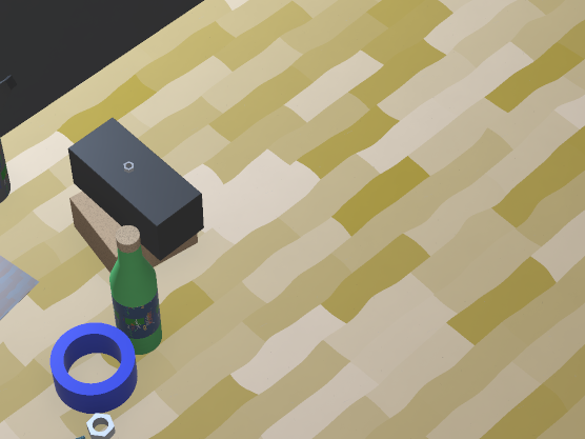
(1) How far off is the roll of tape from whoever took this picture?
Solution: roughly 7 ft
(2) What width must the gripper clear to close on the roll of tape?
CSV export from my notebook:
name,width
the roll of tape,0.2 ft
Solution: 0.2 ft
